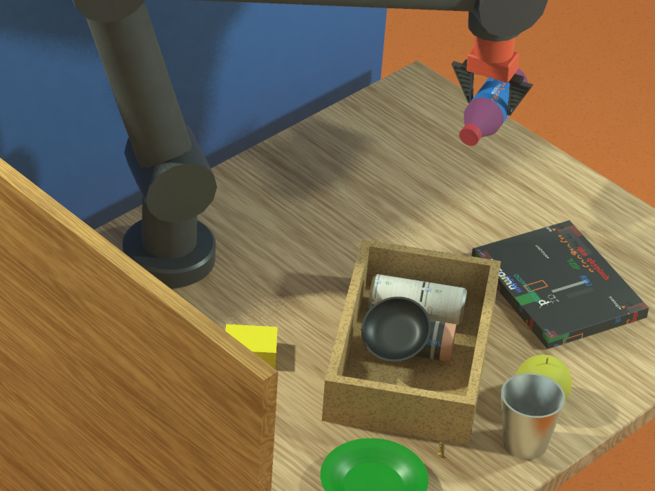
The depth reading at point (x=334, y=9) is 3.5 m.
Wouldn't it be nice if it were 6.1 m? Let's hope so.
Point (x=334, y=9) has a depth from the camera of 3.5 m.
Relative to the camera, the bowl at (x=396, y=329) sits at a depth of 3 m.
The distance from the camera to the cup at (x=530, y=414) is 2.9 m.
